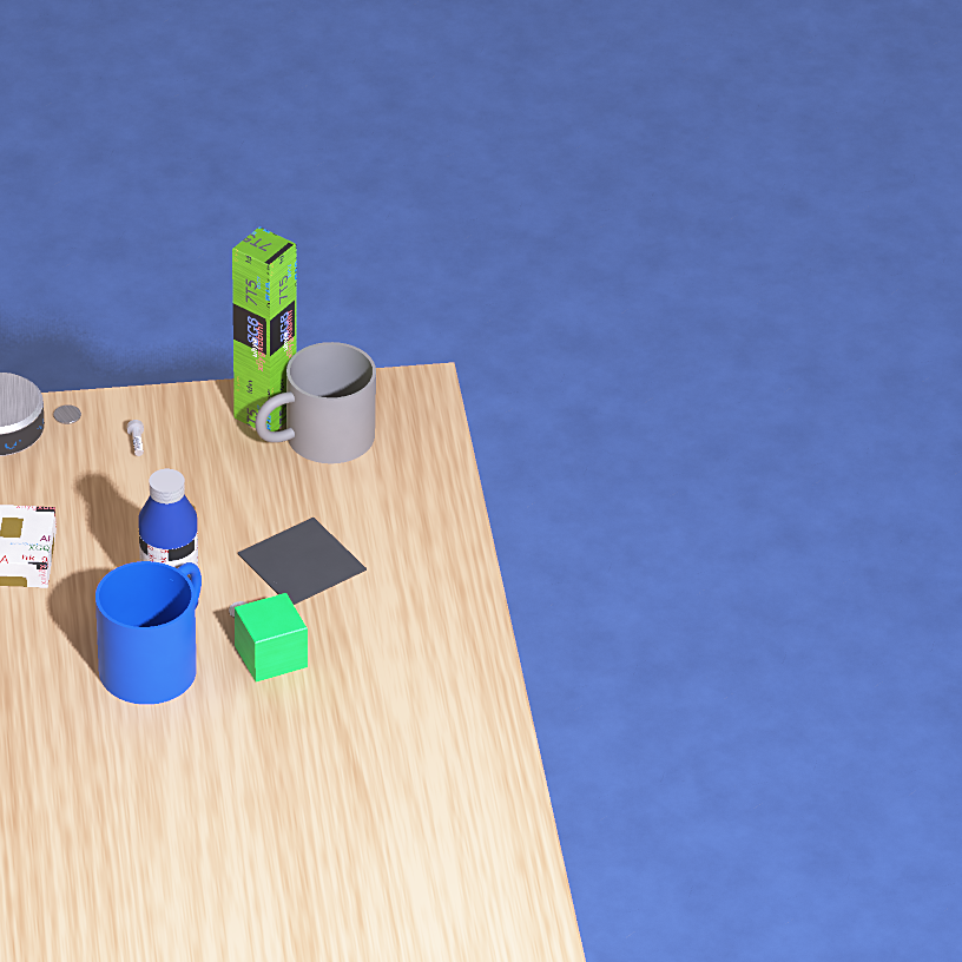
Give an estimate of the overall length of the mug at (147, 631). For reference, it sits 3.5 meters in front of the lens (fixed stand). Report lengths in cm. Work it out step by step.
Depth = 350.0 cm (from the question)
Endpoints: (145, 704), (149, 561)
Size in pixels = √((149 - 145)² + (704 - 561)²) = 143 px
Focal length ≈ 4150 px
Physical size = depth × size in pixels / focal length = 350.0 × 143 / 4150 = 12.1 cm
